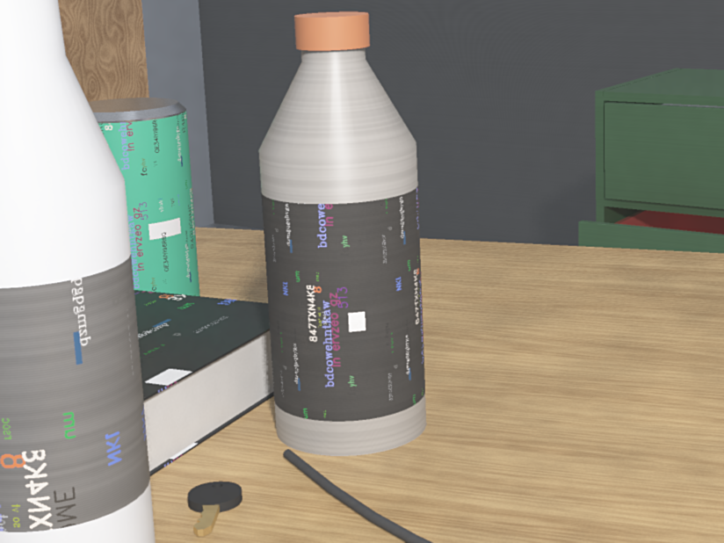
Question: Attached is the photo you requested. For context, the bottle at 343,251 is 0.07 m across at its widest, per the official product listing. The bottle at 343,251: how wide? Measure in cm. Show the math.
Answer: True size = 7.0 cm (from the question)
There's nothing to calculate: the width is 7.0 cm.
